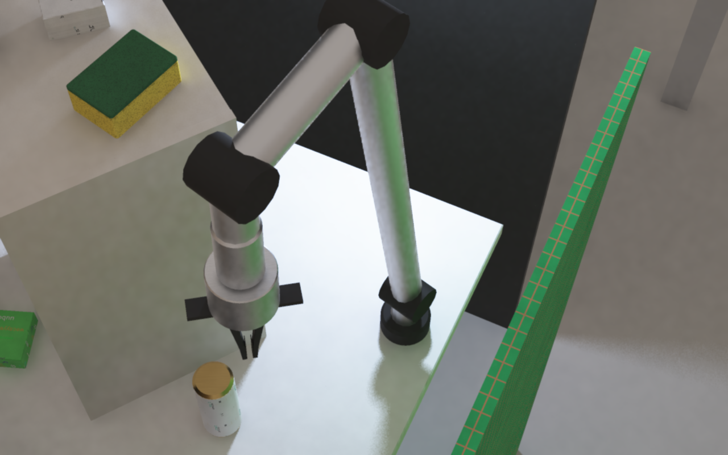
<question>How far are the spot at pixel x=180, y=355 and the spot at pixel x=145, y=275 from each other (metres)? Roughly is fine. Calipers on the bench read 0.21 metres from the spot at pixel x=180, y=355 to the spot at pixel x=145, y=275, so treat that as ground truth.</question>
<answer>0.21</answer>
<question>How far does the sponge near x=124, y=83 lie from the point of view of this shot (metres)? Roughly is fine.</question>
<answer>1.07</answer>
